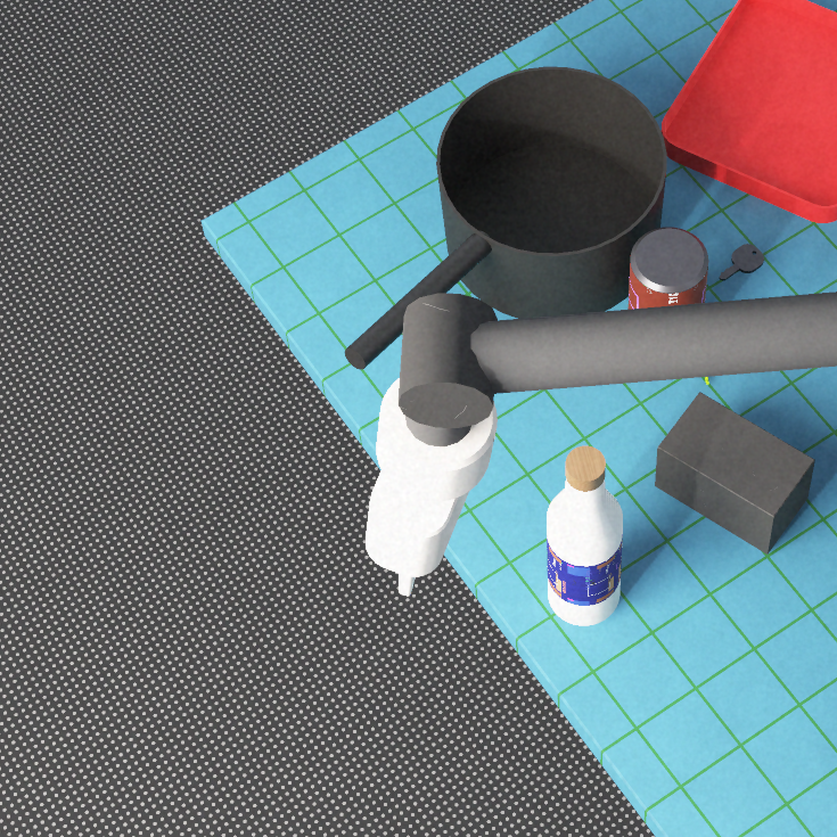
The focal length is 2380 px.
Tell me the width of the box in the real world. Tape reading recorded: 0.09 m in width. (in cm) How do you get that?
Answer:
Physical size = 9.0 cm (as stated)
No estimate is needed, so the answer is 9.0 cm.
